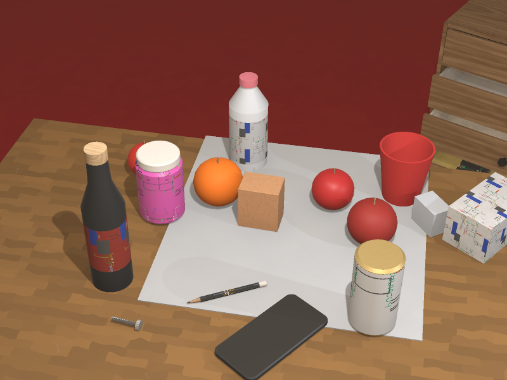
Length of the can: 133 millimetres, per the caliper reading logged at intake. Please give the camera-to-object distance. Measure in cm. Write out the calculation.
Real size = 13.3 cm (as stated)
Edge pixels: (371, 335), (382, 239)
Size in the image = sqrt((382 - 371)**2 + (335 - 239)**2) = 97 px
Focal length ~ 830 px
Distance from the camera = focal length * real size / size in the image = 830 * 13.3 / 97 = 113.8 cm
